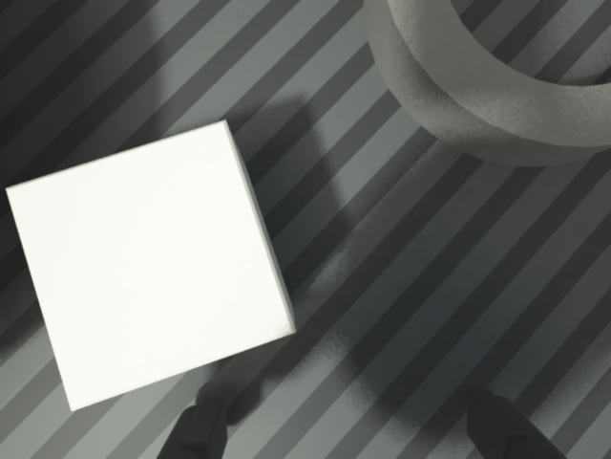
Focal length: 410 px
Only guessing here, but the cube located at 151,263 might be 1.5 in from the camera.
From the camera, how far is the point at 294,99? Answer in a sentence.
Seen from the camera, the point at 294,99 lies at a depth of 5.3 in.
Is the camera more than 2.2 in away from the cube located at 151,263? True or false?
True
